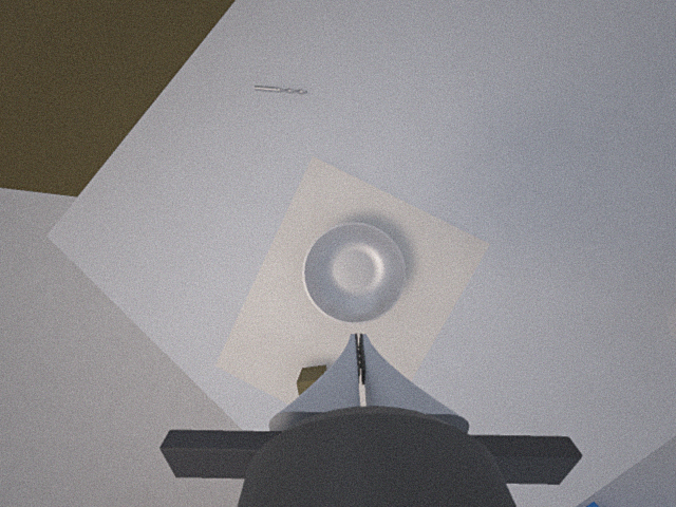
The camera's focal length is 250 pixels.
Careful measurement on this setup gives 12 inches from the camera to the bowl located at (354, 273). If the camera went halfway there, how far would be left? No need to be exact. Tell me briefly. Going by the figure you gave, it's 6 inches.
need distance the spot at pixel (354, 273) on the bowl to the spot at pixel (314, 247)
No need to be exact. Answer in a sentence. From the spot at pixel (354, 273) on the bowl to the spot at pixel (314, 247) it is 2 inches.
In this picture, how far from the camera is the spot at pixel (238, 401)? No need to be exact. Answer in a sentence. The distance from the camera to the spot at pixel (238, 401) is 13 inches.
